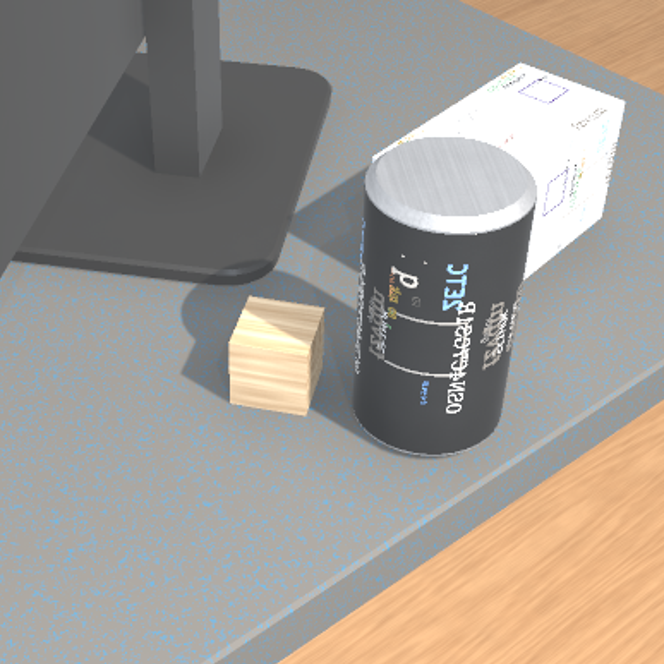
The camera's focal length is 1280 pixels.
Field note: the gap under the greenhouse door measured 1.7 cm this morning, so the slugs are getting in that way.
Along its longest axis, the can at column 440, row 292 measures 13.2 cm.
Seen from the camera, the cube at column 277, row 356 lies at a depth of 55.1 cm.
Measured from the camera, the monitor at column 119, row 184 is 69.3 cm away.
